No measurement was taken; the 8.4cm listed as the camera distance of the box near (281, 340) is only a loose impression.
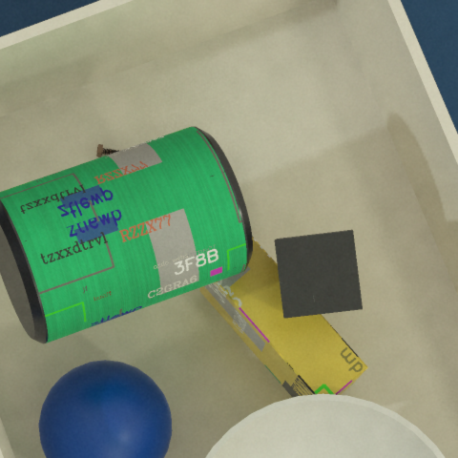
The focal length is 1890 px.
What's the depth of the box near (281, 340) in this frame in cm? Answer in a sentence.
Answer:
I'd say 92.5 cm.
